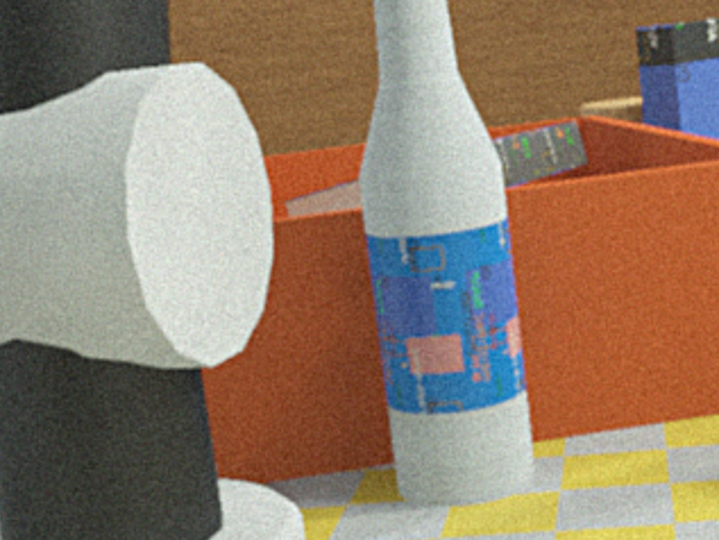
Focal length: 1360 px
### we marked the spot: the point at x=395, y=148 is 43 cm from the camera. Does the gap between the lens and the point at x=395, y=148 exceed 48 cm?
no

